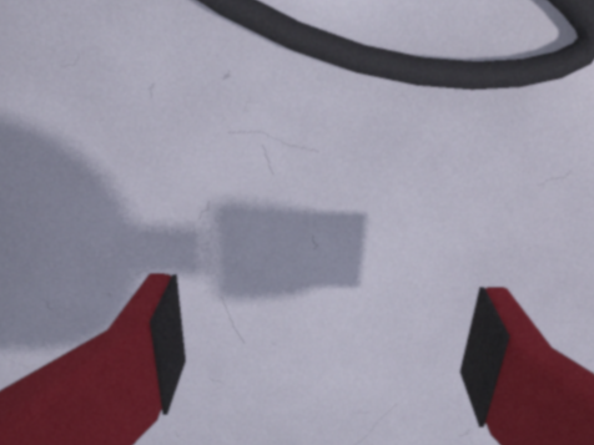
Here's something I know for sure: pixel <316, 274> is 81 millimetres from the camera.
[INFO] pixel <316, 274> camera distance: 81 millimetres
